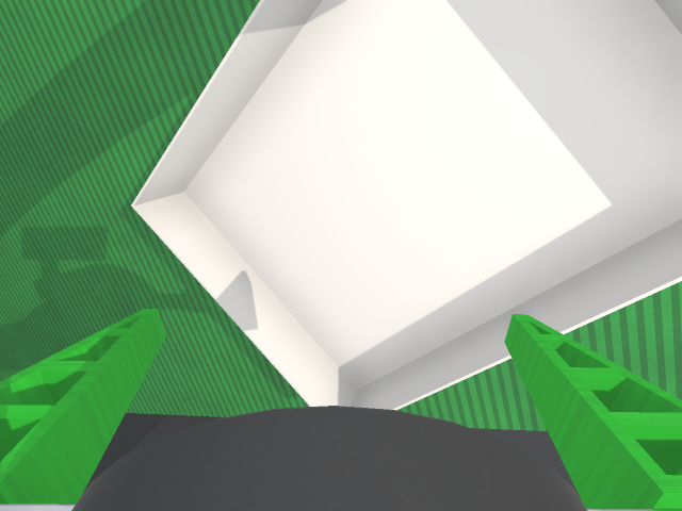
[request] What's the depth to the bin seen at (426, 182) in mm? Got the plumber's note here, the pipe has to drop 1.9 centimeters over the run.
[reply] 251 mm.
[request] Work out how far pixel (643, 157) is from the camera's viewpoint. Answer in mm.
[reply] 205 mm.
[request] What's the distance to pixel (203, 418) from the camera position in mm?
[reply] 1462 mm.
